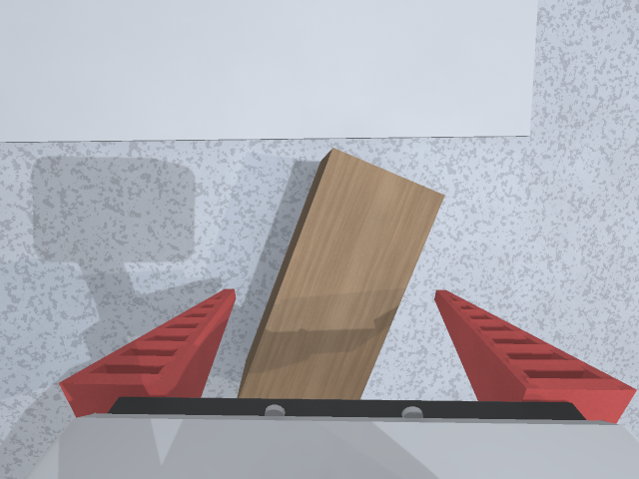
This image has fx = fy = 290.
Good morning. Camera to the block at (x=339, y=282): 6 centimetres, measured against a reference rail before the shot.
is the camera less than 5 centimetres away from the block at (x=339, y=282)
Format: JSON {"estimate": false}
